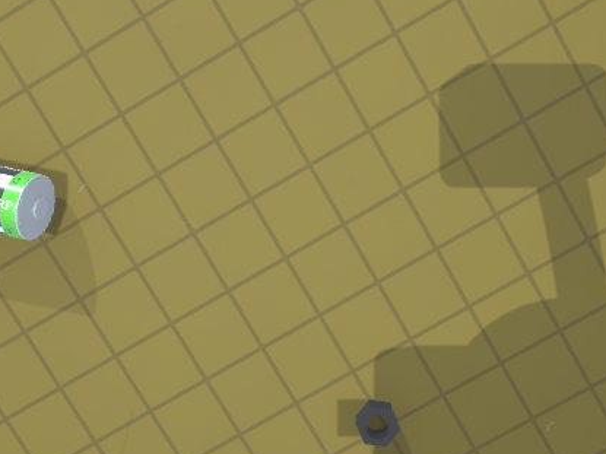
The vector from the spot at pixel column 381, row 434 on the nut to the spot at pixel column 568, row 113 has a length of 123 millimetres.
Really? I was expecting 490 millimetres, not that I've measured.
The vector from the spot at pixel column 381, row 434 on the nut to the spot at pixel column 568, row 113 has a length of 123 millimetres.
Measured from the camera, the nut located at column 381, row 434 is 181 millimetres away.
